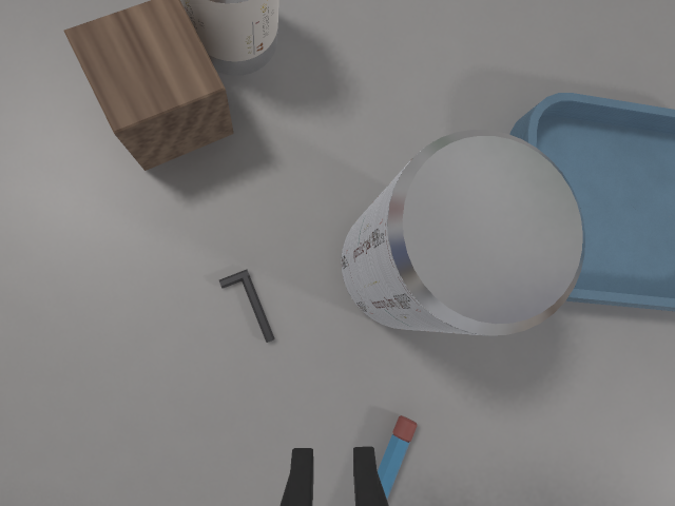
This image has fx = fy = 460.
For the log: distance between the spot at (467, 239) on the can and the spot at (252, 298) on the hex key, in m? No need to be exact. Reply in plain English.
I'd say 0.13 metres.
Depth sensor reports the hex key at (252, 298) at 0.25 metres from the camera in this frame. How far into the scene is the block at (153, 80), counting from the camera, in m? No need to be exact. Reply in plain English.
The depth is 0.21 metres.
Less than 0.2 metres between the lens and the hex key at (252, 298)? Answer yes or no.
no
